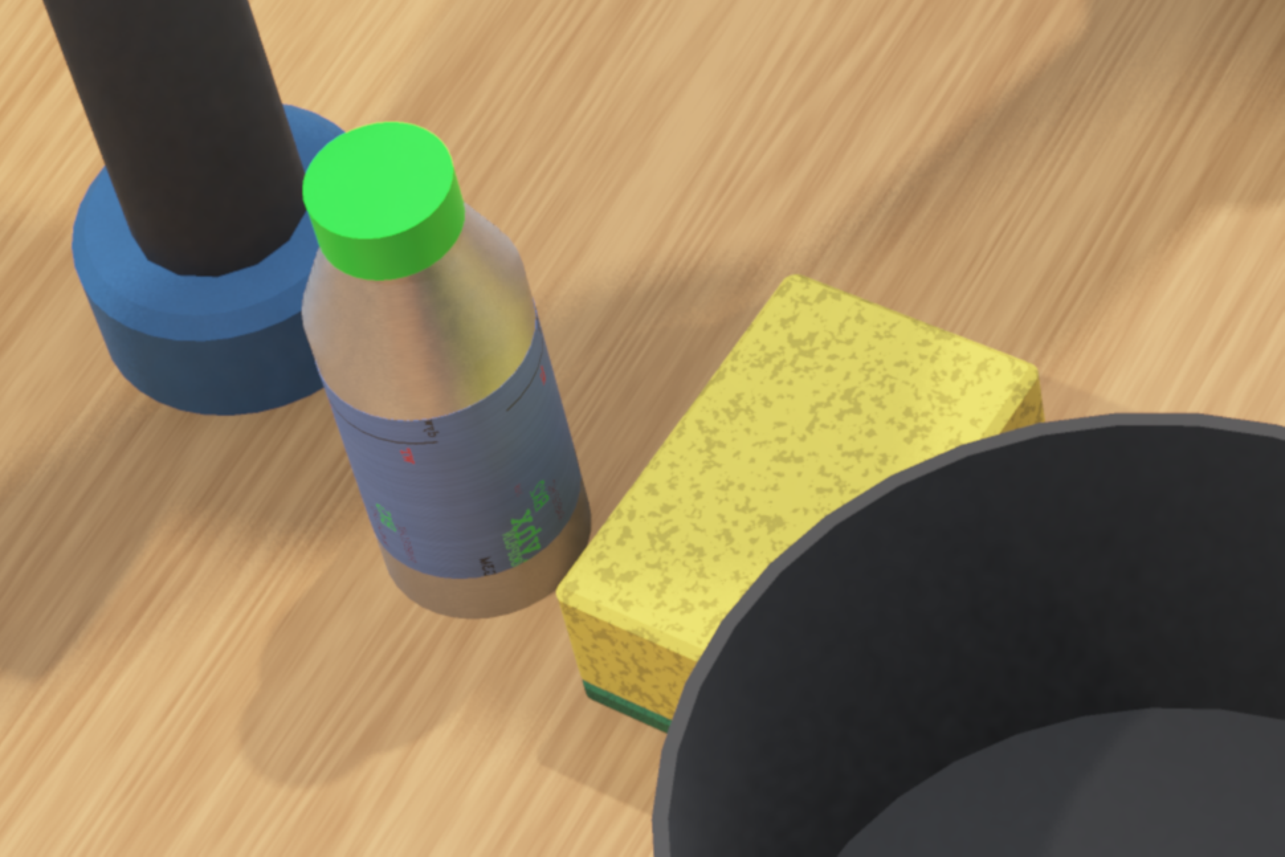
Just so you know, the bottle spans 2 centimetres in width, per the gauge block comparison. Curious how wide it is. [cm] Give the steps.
Physical size ≈ 2.0 cm, as given
There's nothing to calculate: the width is 2.0 cm.
